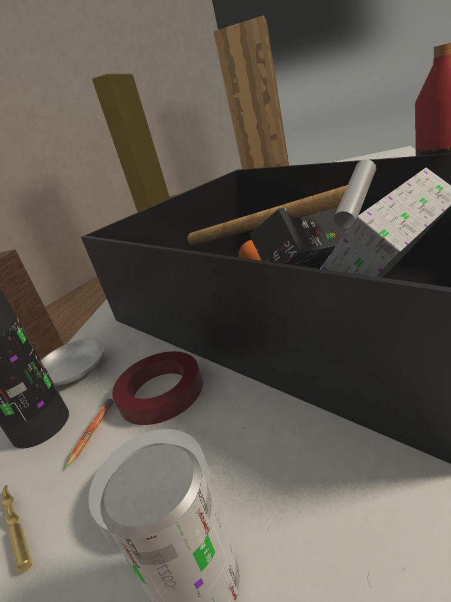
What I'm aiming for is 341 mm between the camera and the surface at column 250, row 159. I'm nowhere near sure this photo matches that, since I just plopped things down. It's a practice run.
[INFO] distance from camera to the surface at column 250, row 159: 2833 mm.
